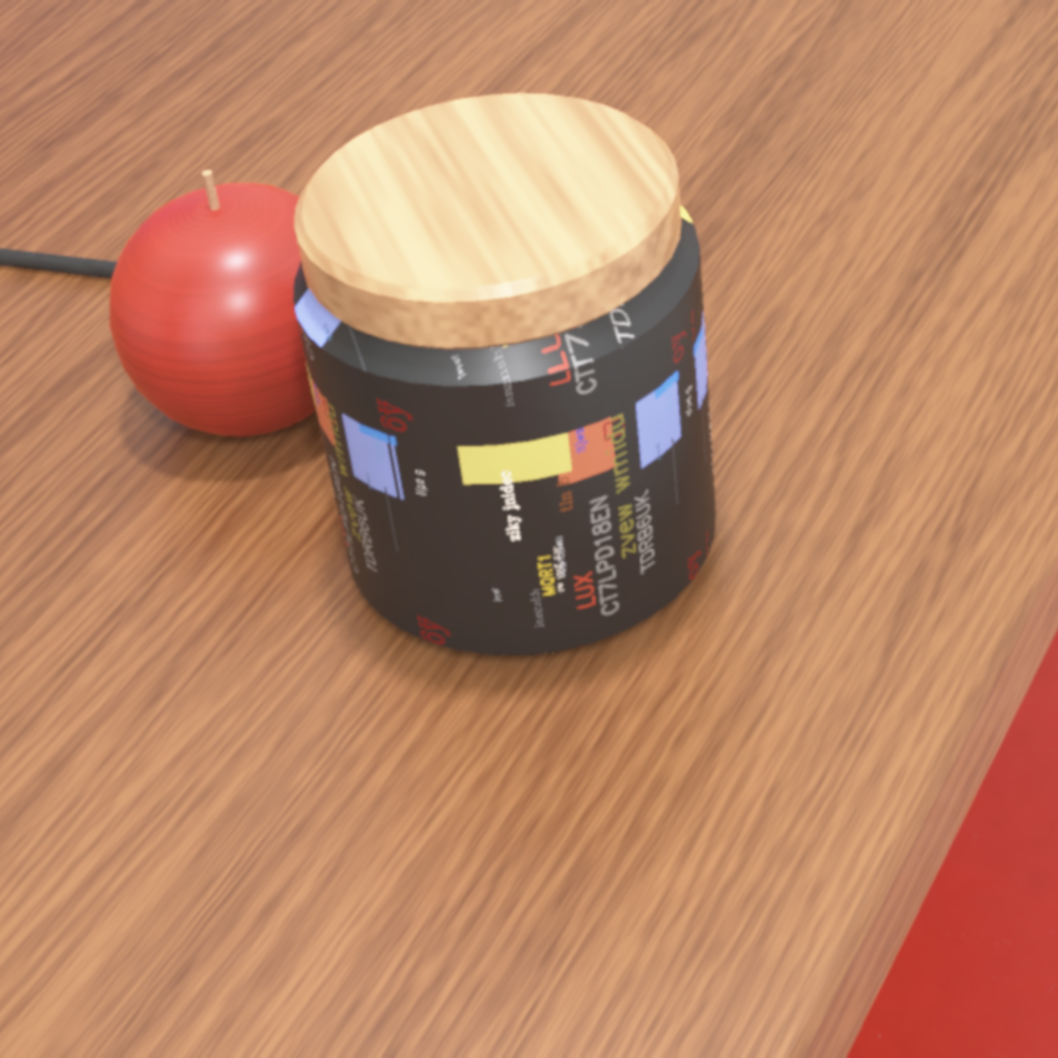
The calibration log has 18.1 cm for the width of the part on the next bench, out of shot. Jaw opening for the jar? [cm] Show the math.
Distance from the camera ≈ 44.7 cm
Edge pixels: (318, 415), (704, 334)
Apparent size = √((704 - 318)² + (415 - 334)²) = 394 px
Focal length ≈ 2060 px
Physical size = distance from the camera × apparent size / focal length = 44.7 × 394 / 2060 = 8.5 cm
